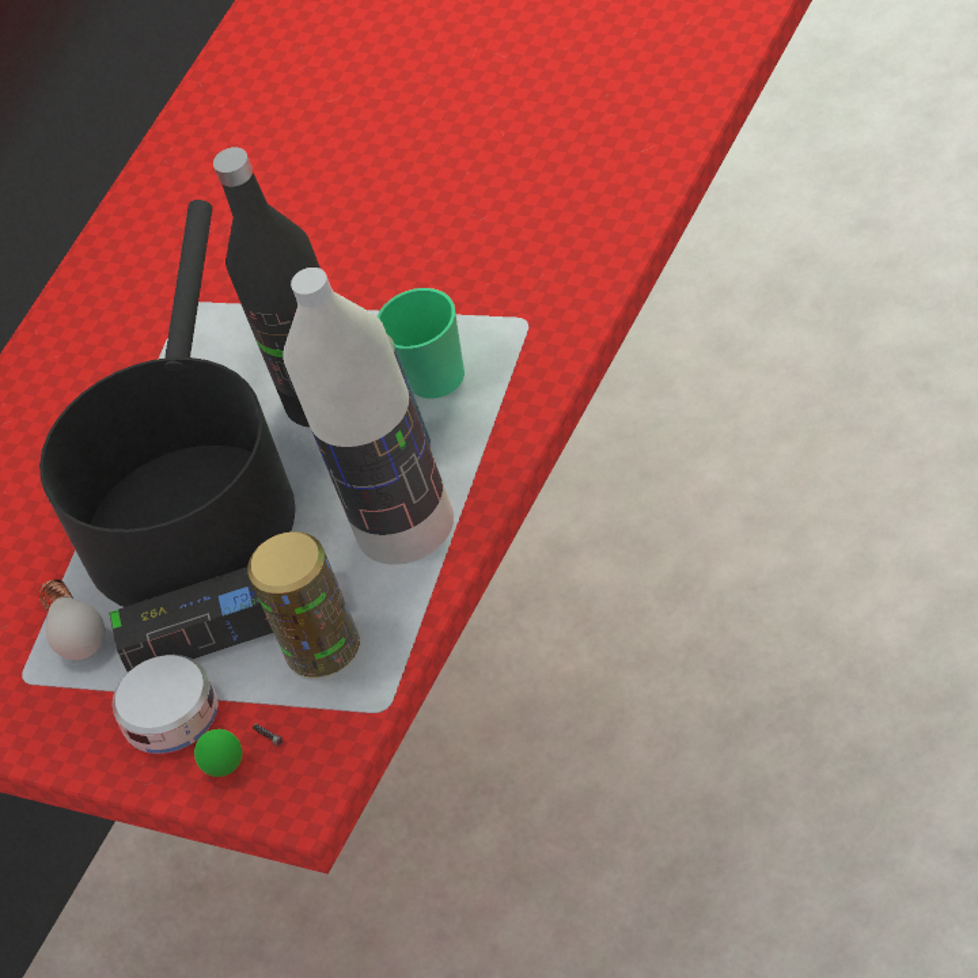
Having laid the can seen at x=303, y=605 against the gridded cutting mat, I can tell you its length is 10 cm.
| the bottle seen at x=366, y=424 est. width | 7 cm |
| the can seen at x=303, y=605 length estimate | 10 cm |
